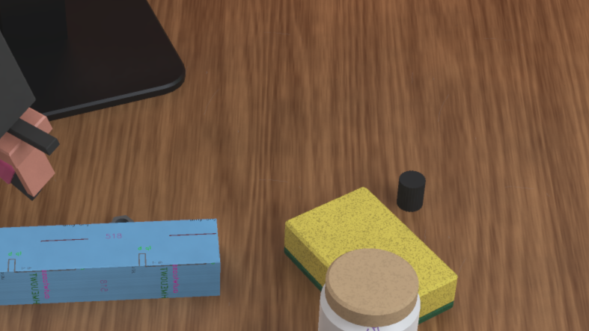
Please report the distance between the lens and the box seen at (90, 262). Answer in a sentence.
Measured from the camera, the box seen at (90, 262) is 1.075 m away.
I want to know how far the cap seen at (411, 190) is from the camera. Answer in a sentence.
In camera coordinates, the cap seen at (411, 190) has a depth of 1.163 m.
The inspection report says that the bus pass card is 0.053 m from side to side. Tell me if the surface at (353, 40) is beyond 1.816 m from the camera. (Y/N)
N.
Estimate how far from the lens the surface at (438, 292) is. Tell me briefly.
The depth of the surface at (438, 292) is 1.079 m.
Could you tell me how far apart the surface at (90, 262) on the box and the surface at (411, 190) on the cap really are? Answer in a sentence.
Measured point to point, the surface at (90, 262) on the box and the surface at (411, 190) on the cap are 0.252 m apart.
